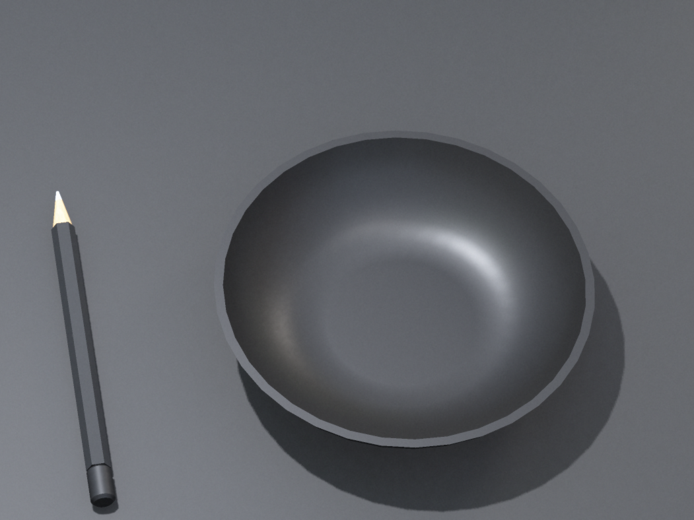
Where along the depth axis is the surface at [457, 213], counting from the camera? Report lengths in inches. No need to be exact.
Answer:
36 inches
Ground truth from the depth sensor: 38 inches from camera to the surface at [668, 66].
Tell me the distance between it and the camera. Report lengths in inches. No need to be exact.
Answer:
38 inches
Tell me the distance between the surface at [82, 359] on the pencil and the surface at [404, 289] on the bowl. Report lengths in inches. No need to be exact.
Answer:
4 inches
